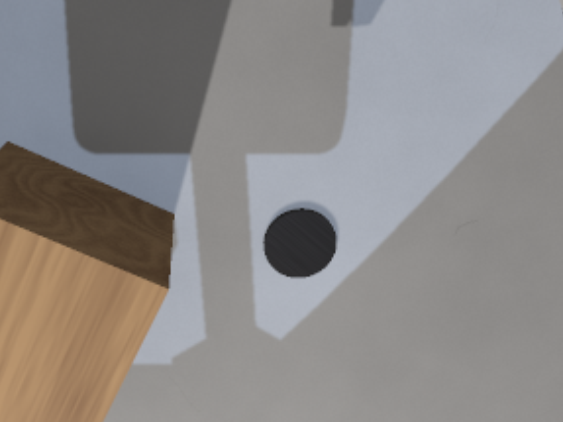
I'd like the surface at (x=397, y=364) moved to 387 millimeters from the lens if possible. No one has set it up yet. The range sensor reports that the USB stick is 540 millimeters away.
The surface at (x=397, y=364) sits 230 millimeters from the camera.
